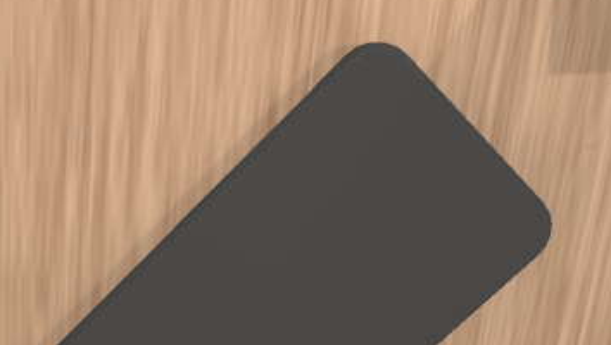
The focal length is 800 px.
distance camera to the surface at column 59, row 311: 9 inches
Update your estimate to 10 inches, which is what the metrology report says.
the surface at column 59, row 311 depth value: 10 inches
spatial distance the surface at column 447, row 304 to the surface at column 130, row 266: 4 inches
